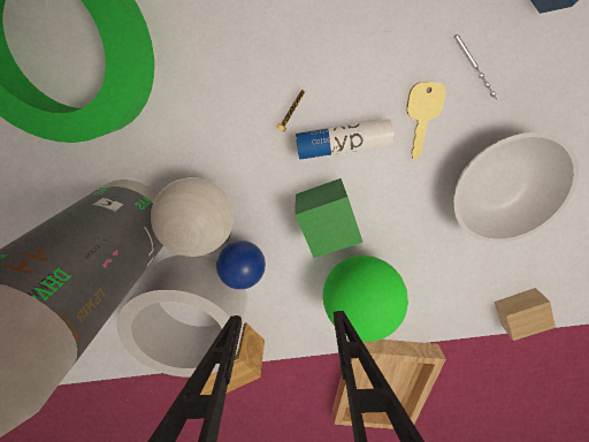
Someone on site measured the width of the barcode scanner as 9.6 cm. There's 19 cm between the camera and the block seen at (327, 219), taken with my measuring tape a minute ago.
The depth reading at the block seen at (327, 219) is 19 cm.
